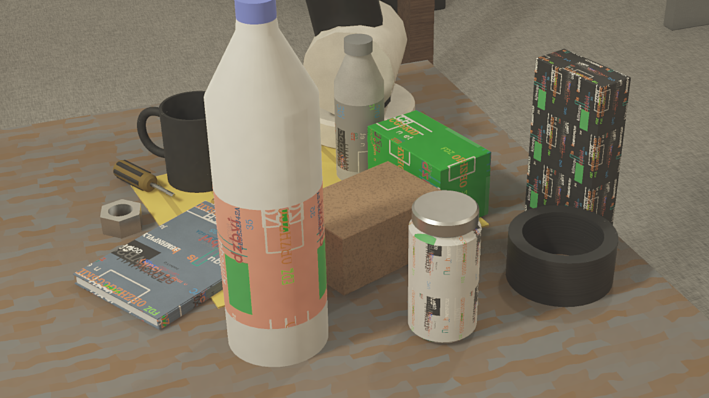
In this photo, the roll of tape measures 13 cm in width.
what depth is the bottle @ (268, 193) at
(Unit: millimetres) 1109 millimetres from the camera.
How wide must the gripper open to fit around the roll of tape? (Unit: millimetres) You said it's 130 millimetres.
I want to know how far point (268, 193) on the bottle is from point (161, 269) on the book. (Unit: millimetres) I get 312 millimetres.
